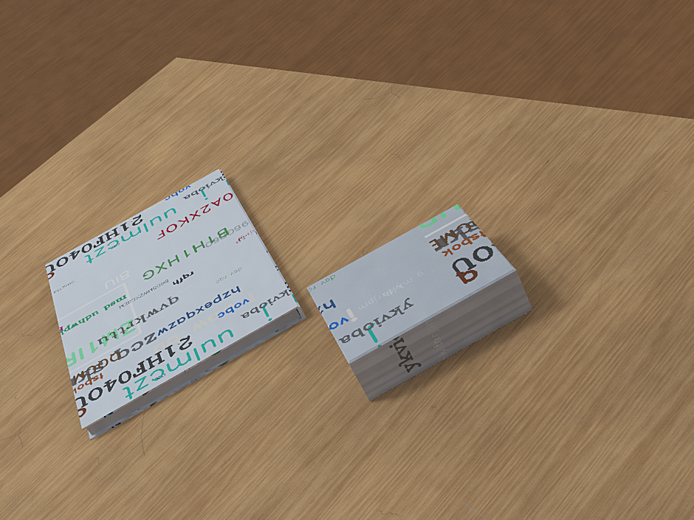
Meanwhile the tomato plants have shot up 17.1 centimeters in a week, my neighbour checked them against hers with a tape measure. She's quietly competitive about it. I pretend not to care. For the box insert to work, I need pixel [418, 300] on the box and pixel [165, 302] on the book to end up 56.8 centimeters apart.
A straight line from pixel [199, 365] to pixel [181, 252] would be 11 centimeters long.
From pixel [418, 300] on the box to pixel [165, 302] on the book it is 18.1 centimeters.
